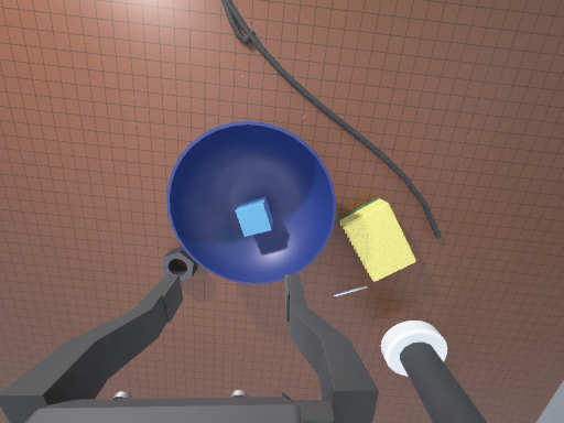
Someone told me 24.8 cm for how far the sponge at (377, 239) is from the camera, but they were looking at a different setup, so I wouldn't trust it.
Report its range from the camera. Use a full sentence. The sponge at (377, 239) has a depth from the camera of 26.1 cm.
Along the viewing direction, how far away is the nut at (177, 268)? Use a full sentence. Measured from the camera, the nut at (177, 268) is 30.1 cm away.
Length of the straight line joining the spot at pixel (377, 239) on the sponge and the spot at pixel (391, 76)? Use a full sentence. A string stretched from the spot at pixel (377, 239) on the sponge to the spot at pixel (391, 76) would measure 18.1 cm.
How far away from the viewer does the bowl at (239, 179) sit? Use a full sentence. The distance from the camera to the bowl at (239, 179) is 26.7 cm.
